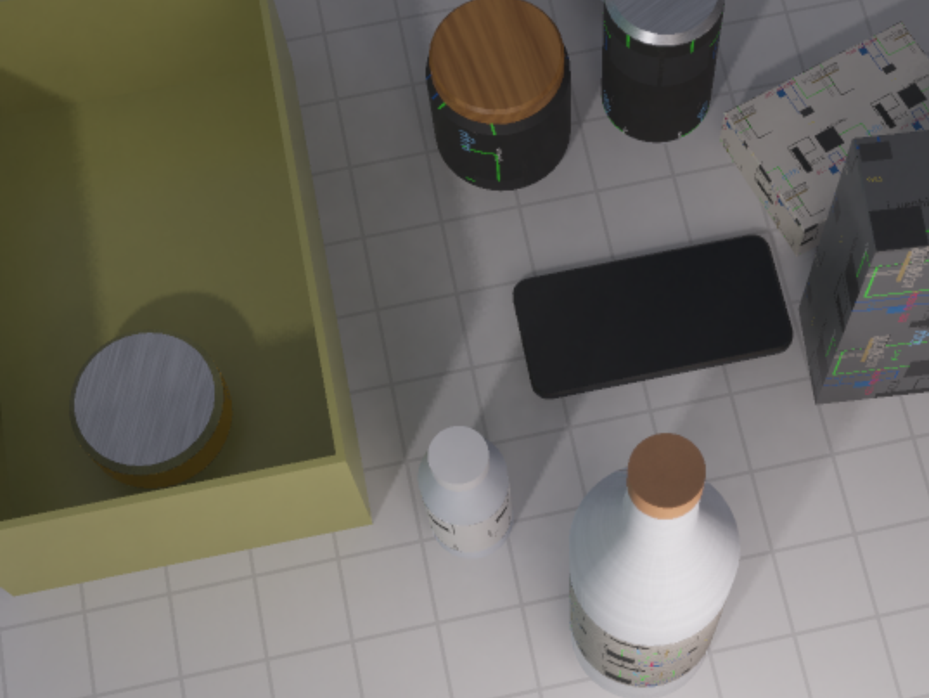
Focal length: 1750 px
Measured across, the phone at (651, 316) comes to 0.072m.
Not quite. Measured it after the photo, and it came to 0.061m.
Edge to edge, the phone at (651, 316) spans 0.061m.
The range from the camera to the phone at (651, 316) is 0.848m.
